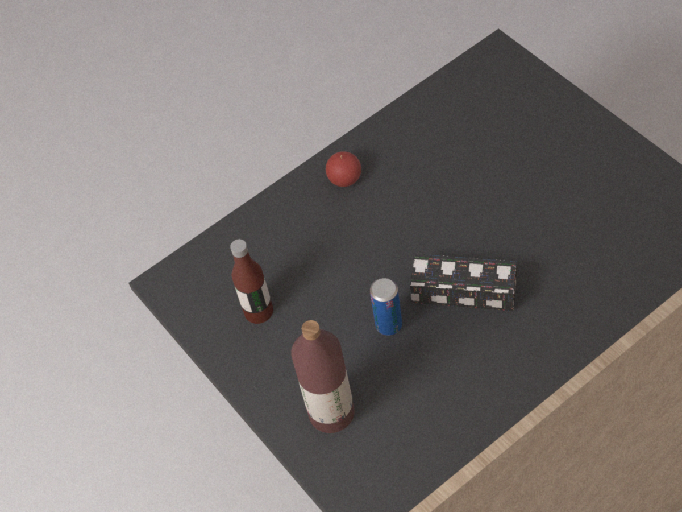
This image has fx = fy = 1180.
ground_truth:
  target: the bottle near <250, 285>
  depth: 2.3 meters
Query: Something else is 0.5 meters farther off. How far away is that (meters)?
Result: 2.8 meters
